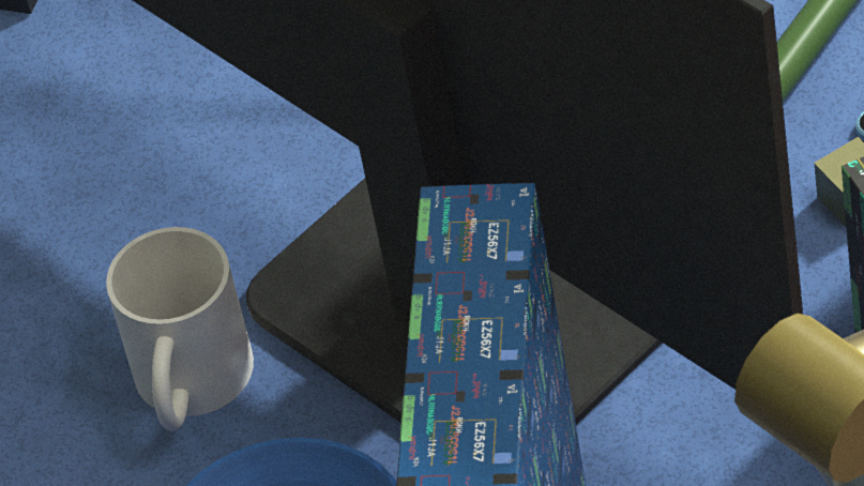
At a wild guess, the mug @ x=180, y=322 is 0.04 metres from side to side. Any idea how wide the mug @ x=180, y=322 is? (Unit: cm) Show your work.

Depth ≈ 233.2 cm
Edges: (123, 342), (240, 307)
Span in the image = sqrt((240 - 123)^2 + (342 - 307)^2) = 122 px
Focal length ≈ 4140 px
Physical span = depth * span in the image / focal length = 233.2 * 122 / 4140 = 6.9 cm
